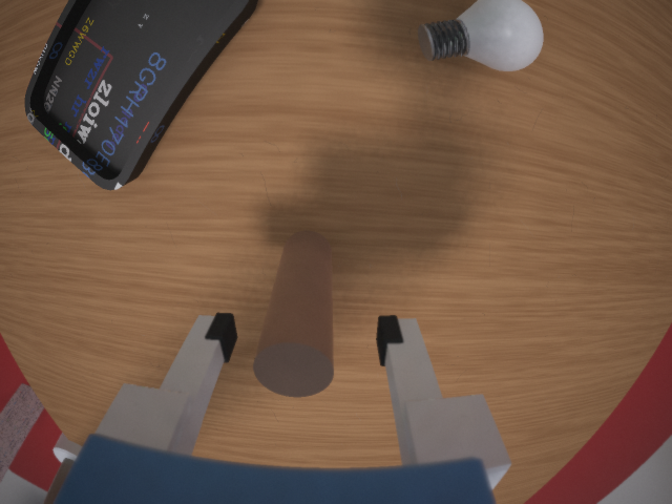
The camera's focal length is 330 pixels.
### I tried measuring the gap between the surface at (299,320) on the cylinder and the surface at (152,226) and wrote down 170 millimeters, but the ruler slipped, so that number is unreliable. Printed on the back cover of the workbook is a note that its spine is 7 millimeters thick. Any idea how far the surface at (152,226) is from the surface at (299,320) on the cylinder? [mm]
117

